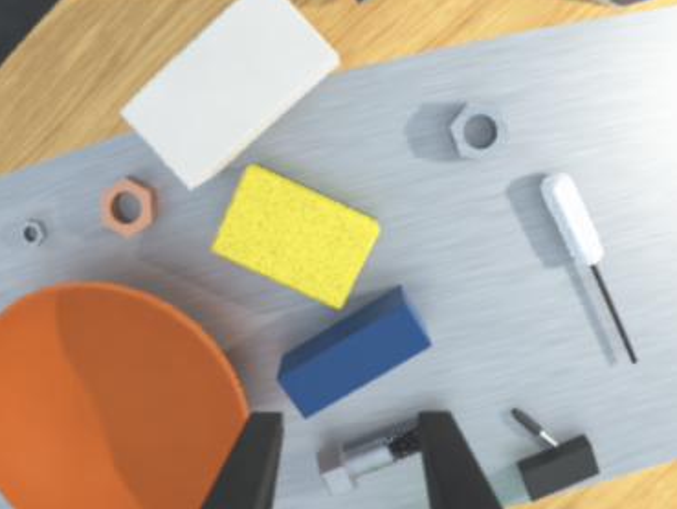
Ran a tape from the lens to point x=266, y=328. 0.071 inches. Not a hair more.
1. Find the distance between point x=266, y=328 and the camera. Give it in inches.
About 18 inches, going by the photo. Is 0.071 inches a typo?
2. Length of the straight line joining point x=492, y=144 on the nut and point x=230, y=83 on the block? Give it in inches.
Roughly 6.3 inches in a straight line.
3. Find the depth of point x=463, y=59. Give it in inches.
Maybe 16.5 inches.
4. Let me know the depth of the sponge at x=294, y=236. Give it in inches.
About 16.4 inches from the camera.
